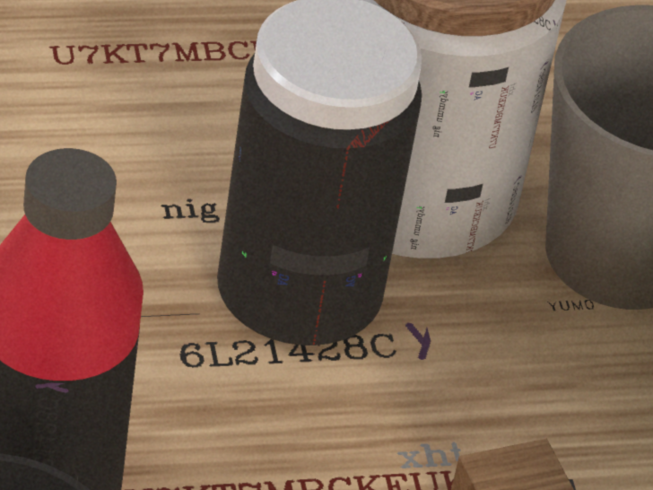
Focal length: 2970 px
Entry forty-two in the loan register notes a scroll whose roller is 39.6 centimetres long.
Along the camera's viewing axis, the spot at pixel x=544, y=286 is 121.1 centimetres out.
